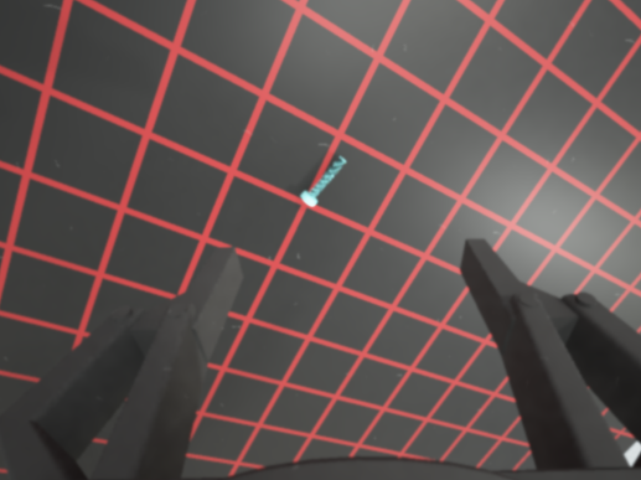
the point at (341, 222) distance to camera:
0.232 m
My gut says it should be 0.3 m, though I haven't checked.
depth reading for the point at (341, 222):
0.232 m
